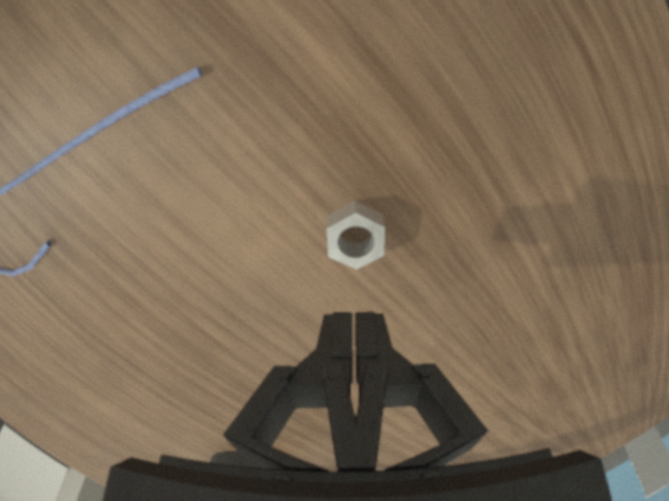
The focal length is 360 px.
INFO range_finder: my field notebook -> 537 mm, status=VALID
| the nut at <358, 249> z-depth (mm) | 171 |
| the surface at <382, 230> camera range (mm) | 157 |
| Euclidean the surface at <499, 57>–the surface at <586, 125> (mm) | 58 |
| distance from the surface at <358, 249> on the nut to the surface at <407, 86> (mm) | 79 |
